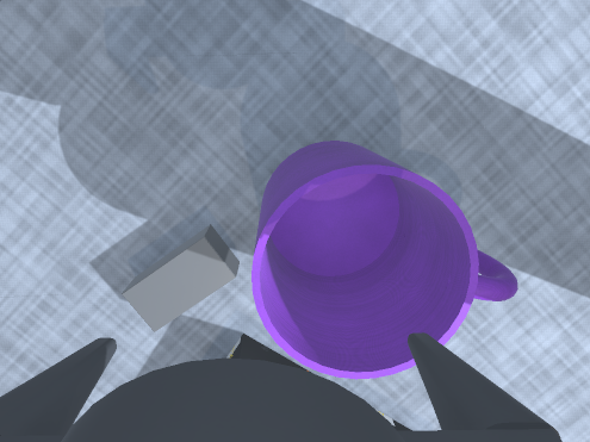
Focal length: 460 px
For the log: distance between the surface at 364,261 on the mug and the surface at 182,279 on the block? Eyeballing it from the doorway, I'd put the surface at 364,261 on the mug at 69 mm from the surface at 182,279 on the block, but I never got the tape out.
104 mm
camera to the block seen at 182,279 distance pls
247 mm
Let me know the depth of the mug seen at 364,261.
271 mm
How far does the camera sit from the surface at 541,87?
254 mm
